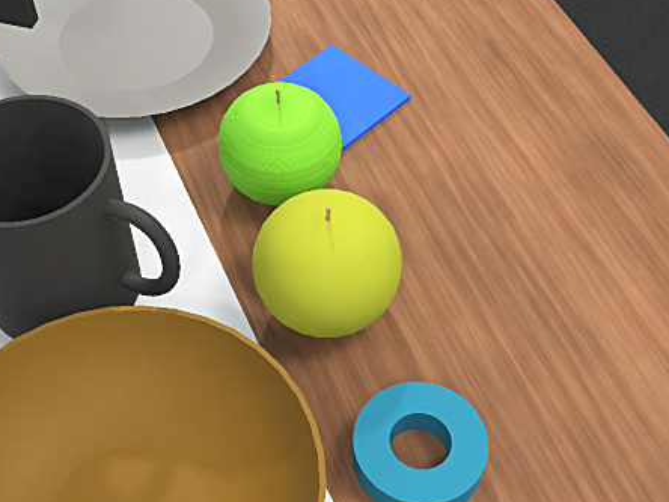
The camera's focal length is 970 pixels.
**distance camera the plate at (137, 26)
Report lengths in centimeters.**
About 70.9 cm

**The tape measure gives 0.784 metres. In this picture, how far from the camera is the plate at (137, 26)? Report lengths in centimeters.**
78.4 cm

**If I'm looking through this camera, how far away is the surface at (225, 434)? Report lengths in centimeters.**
About 55.6 cm

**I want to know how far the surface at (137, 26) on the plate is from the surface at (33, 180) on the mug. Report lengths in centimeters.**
About 21.8 cm

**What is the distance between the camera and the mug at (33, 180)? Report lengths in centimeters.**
About 61.7 cm

